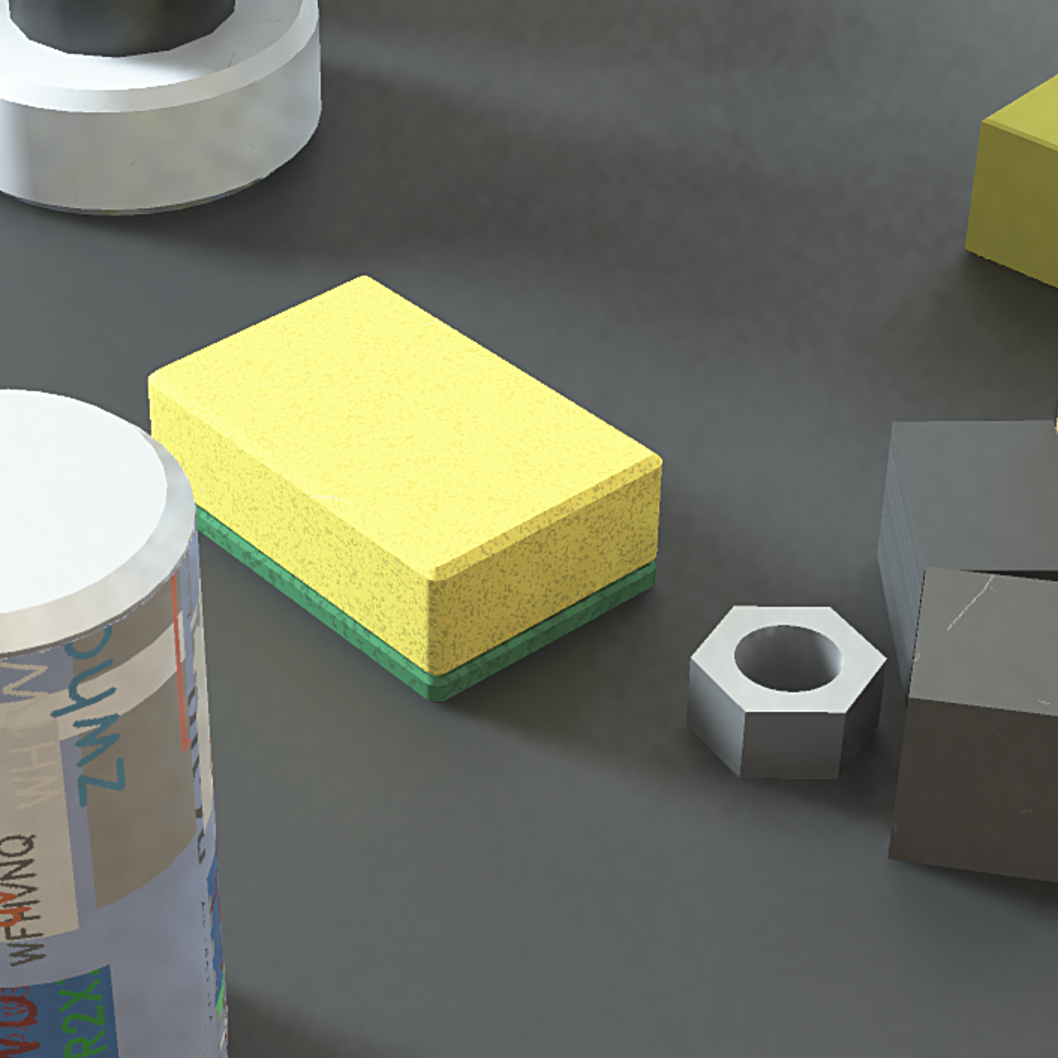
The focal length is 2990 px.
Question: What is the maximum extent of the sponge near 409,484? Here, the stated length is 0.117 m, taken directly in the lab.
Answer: 0.117 m

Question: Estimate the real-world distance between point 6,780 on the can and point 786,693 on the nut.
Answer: 0.22 m

